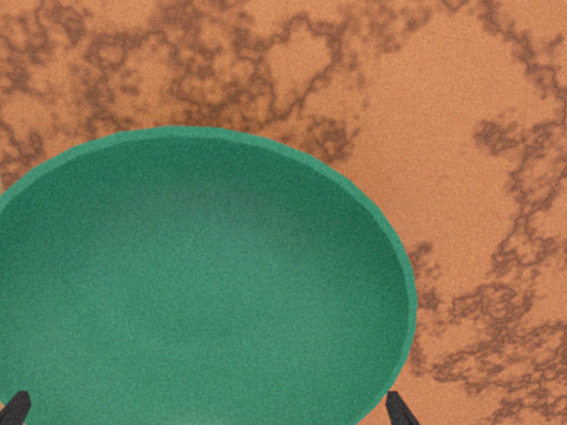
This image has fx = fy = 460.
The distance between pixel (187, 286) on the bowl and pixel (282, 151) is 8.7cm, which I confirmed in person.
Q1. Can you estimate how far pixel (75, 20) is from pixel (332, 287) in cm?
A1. 13.3

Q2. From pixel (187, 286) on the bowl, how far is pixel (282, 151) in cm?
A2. 8.7

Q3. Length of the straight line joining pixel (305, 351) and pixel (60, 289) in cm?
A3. 10.4

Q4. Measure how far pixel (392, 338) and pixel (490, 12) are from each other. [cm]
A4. 11.6

